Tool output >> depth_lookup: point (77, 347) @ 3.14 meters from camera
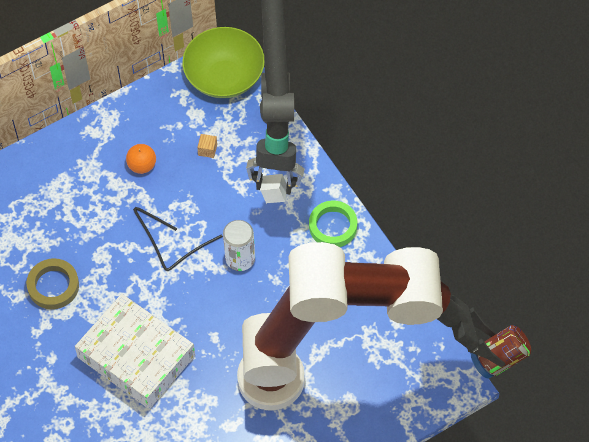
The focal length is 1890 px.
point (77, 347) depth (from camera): 3.14 meters
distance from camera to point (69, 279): 3.23 meters
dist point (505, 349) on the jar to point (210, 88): 0.77 meters
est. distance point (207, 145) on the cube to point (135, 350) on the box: 0.42 meters
